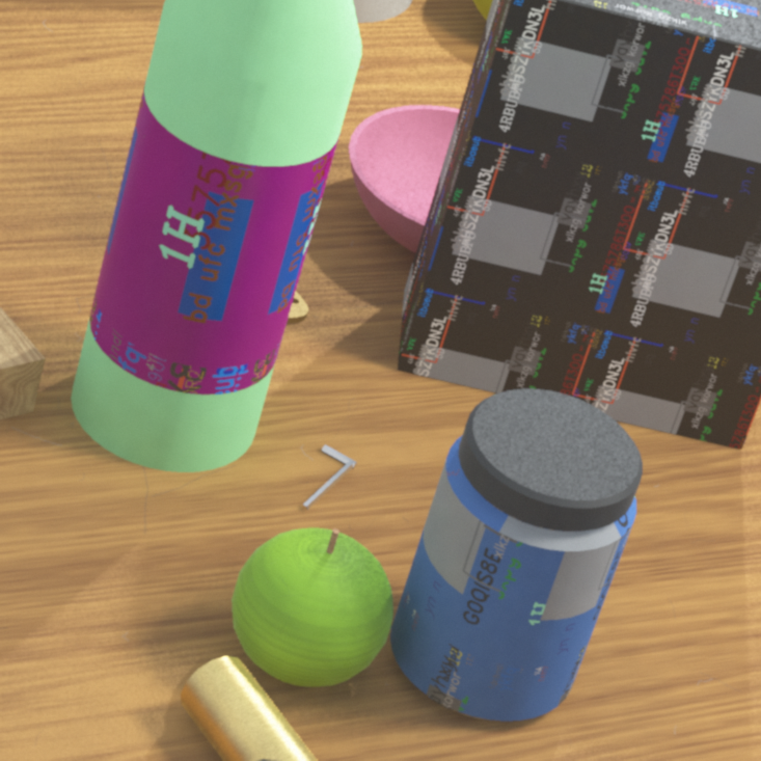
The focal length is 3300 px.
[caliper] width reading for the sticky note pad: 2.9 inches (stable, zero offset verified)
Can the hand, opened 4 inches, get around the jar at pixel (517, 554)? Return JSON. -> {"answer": true}
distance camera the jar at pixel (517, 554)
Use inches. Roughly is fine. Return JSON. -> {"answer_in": 47}
